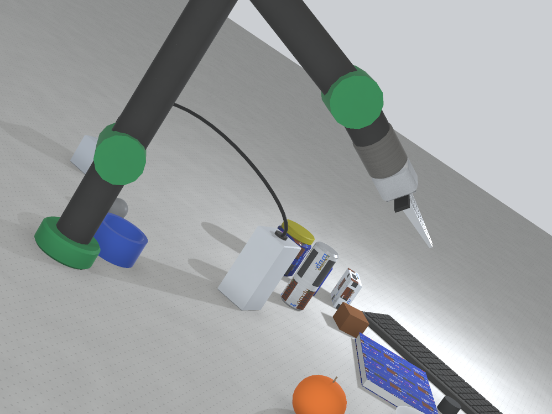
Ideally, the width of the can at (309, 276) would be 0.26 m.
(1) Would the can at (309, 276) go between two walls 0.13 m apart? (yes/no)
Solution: yes
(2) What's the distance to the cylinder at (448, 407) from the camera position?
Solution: 1.9 m
